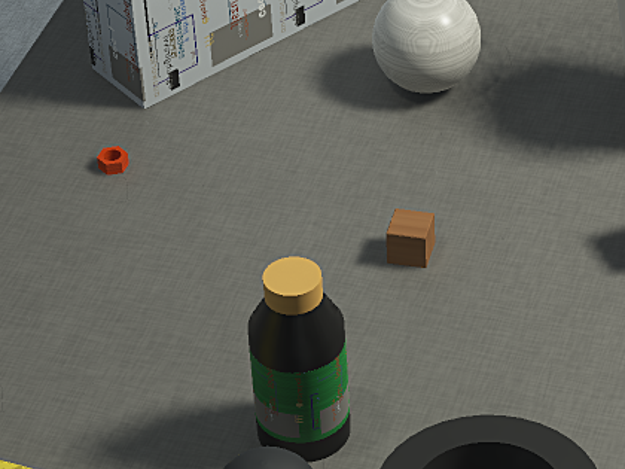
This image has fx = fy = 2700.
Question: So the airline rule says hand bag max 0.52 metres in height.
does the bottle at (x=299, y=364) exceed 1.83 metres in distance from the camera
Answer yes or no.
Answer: no

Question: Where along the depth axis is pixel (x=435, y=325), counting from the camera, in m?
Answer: 1.5 metres

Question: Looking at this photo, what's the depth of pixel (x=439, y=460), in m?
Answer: 1.36 metres

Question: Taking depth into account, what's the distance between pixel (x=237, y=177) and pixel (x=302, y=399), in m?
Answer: 0.25 metres

